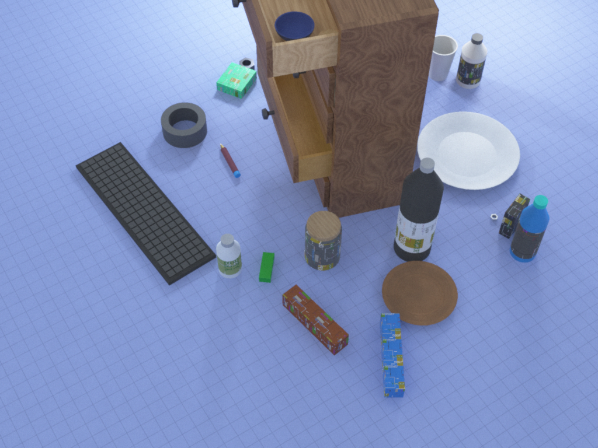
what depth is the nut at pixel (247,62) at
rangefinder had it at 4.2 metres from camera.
4.2 metres
